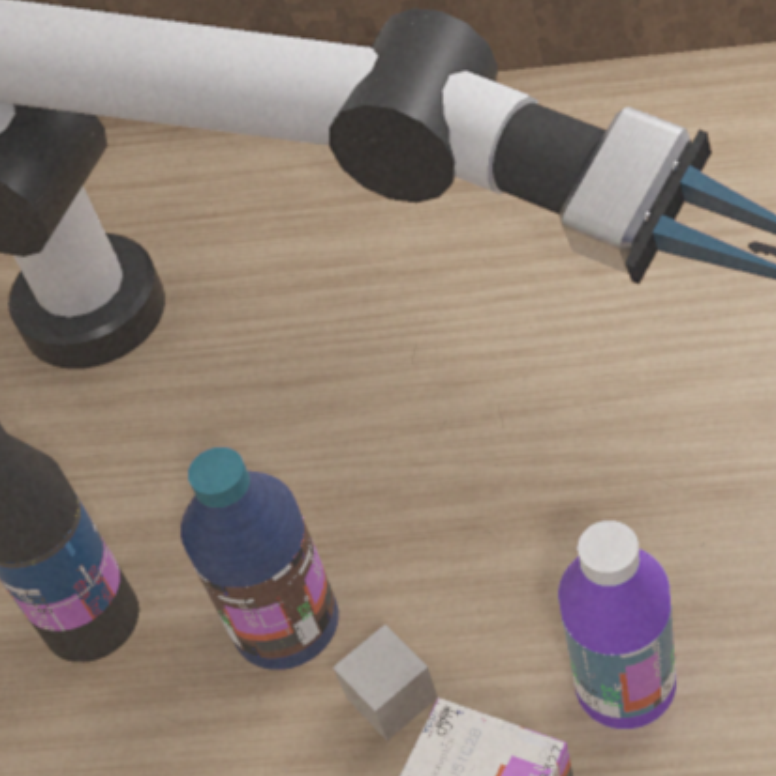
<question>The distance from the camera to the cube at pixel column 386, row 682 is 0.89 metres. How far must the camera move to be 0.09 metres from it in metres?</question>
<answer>Going by the figure you gave, it's 0.8 metres.</answer>
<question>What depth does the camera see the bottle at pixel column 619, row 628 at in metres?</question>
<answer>The bottle at pixel column 619, row 628 has a depth from the camera of 0.82 metres.</answer>
